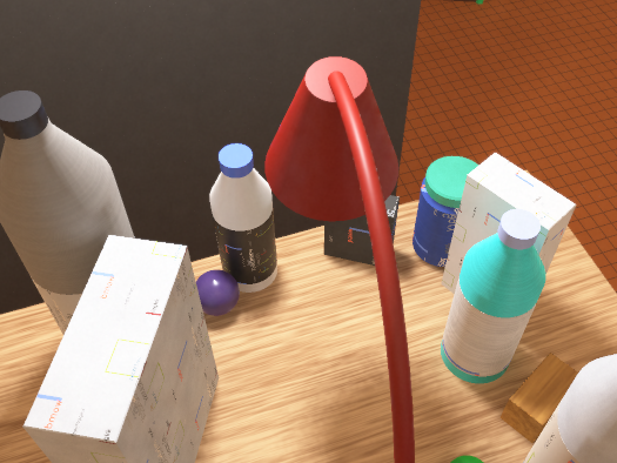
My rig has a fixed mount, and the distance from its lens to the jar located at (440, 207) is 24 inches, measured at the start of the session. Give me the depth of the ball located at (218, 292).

approx. 24.2 inches

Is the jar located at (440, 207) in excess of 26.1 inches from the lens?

no

